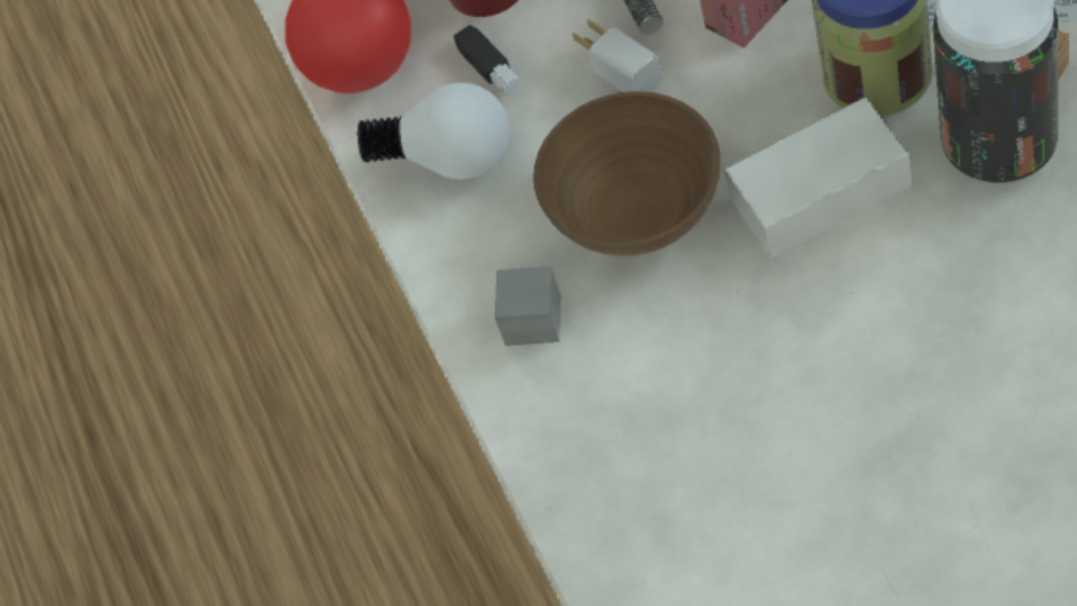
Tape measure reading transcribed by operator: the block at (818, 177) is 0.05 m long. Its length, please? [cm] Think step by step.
True size = 5.0 cm (from the question)
So the length is 5.0 cm.
